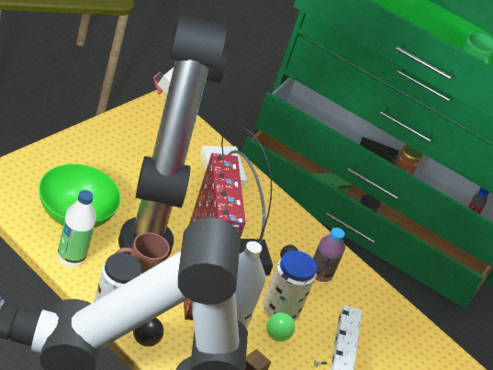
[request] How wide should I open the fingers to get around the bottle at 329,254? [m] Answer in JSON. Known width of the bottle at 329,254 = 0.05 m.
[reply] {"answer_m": 0.05}
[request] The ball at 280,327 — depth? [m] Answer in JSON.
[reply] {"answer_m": 2.68}
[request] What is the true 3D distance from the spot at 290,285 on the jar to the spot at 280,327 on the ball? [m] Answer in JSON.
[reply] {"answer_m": 0.08}
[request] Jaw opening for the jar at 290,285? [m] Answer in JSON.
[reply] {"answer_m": 0.08}
